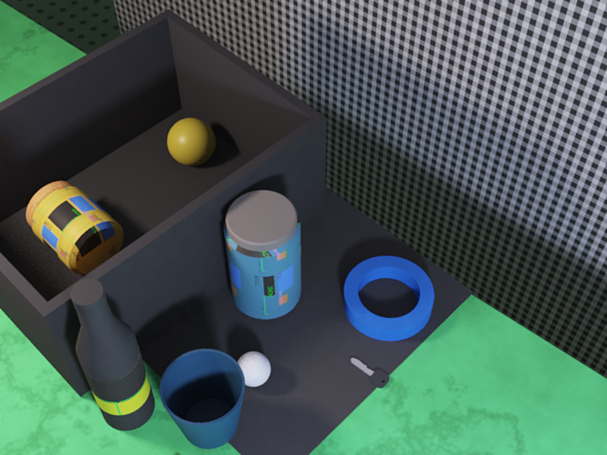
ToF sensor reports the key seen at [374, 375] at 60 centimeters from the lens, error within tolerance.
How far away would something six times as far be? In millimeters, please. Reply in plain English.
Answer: That comes to 3600 millimeters.
